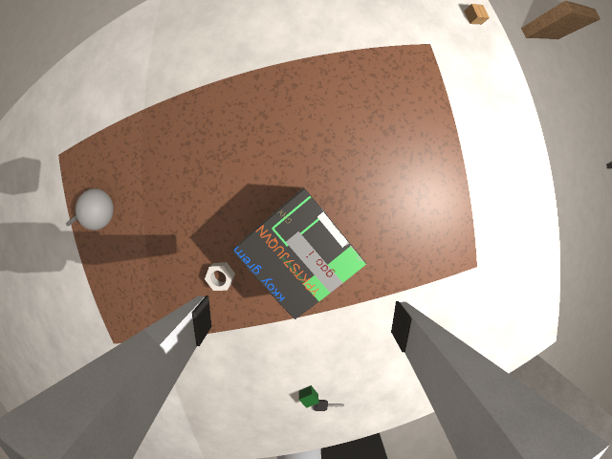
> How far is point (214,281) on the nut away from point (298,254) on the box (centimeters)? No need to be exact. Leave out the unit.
14
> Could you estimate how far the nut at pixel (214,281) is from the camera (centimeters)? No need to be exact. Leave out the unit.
34
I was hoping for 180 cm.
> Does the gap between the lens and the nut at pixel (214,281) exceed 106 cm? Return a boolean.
False
